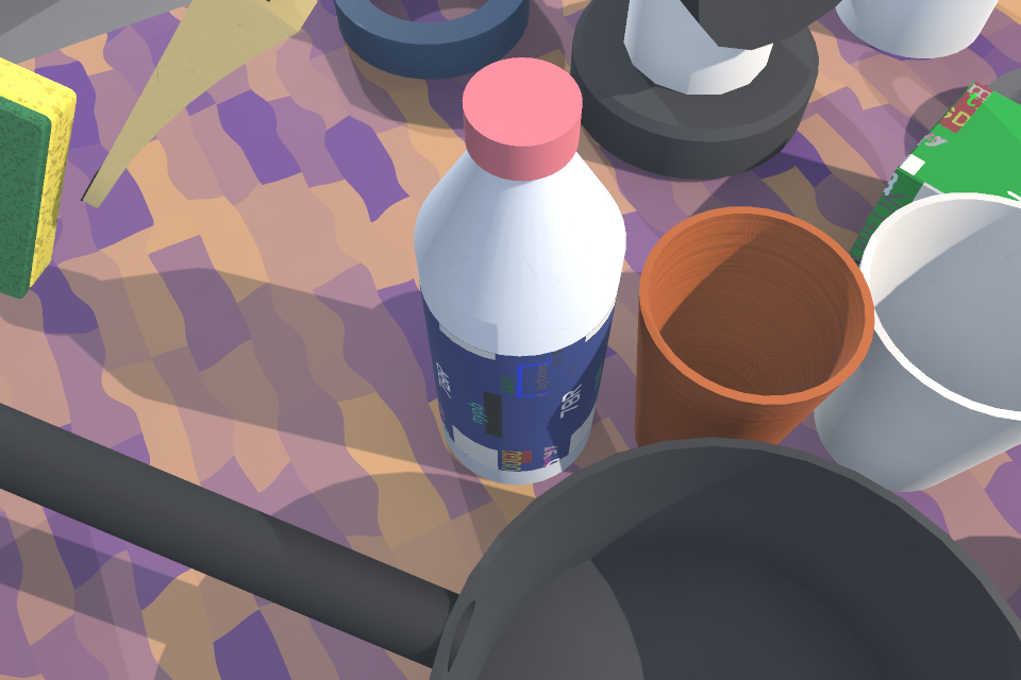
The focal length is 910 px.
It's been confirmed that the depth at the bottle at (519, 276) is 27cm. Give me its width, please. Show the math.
Depth = 27.0 cm (given)
Edges: (415, 251), (617, 290)
Span in the image = √((617 − 415)² + (290 − 251)²) = 206 px
Real span = depth × span in the image ÷ focal length = 27.0 × 206 ÷ 910 = 6.1 cm
